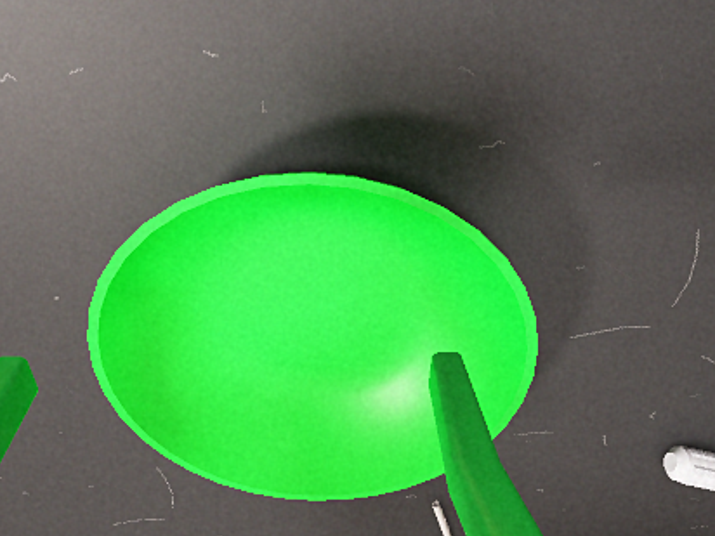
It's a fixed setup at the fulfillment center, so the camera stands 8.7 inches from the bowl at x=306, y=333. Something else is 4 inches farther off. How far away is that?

12.7 inches

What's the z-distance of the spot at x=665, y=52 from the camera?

6.7 inches

